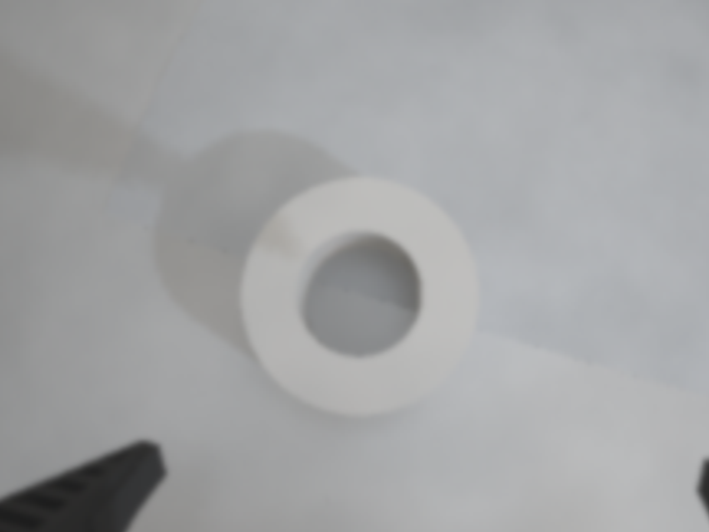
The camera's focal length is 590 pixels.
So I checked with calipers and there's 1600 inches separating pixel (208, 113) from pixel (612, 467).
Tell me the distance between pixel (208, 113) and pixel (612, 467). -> Roughly 6.5 inches. The 1600 inches figure must have the wrong number or unit.
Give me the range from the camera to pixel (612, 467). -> 6.1 inches
